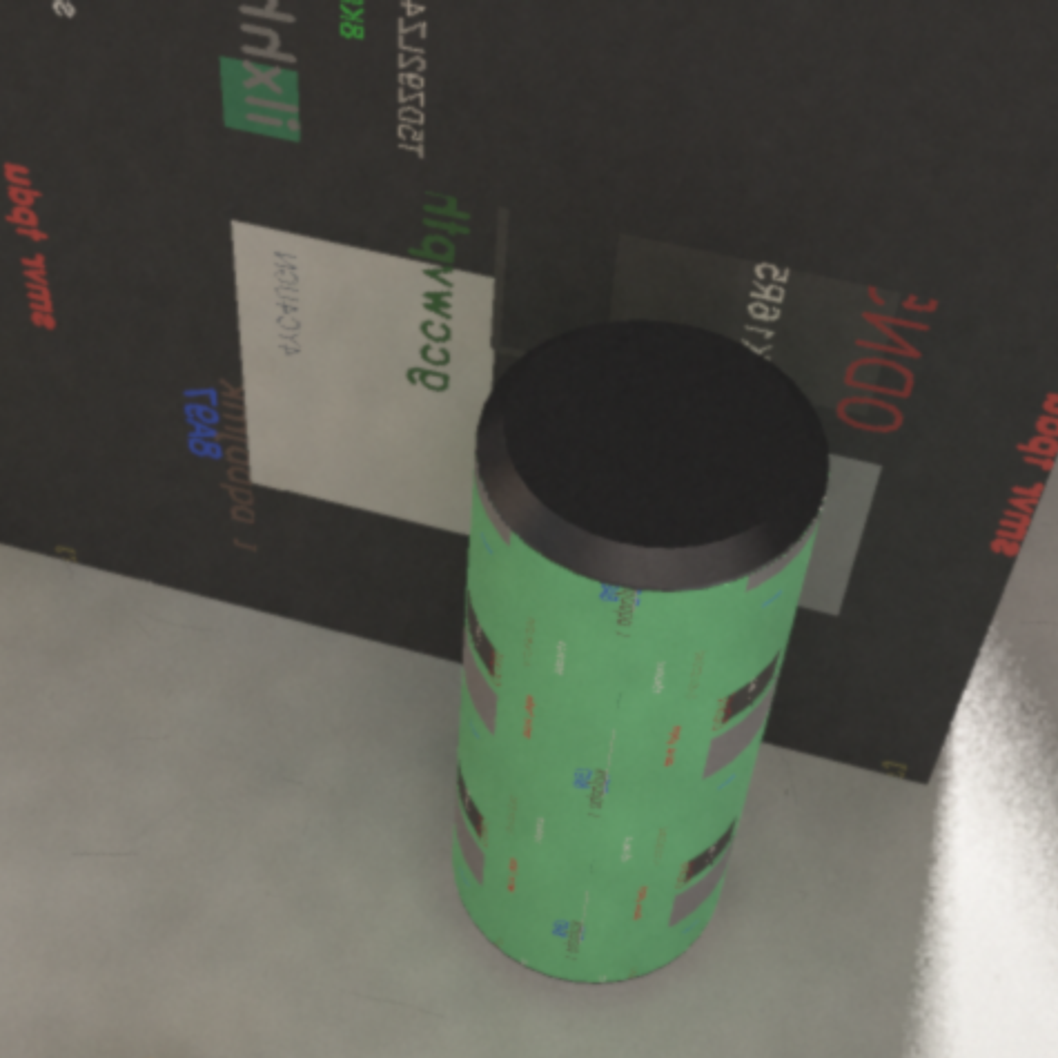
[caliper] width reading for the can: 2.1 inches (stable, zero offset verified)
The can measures 2.1 inches across.
